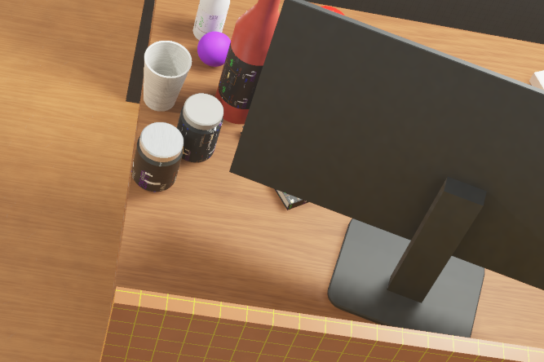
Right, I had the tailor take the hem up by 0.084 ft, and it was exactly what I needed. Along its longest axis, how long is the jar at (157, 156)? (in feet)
0.4 ft

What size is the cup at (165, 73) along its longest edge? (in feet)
0.4 ft

